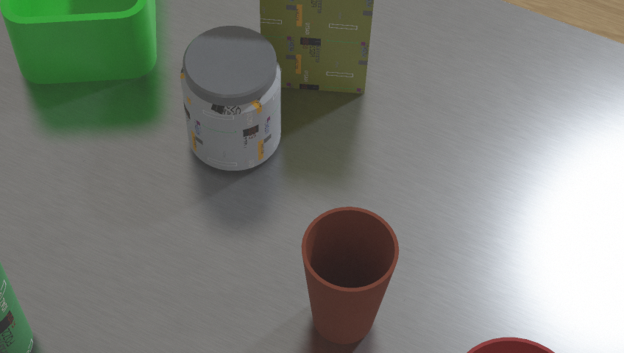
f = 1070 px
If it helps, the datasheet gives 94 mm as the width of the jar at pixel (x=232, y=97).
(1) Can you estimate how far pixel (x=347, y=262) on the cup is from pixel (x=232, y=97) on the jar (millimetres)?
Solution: 188 mm
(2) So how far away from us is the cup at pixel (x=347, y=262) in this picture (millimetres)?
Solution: 988 mm
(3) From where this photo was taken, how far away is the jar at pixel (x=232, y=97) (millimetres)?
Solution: 999 mm
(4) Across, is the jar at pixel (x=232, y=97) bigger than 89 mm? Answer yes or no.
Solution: Yes
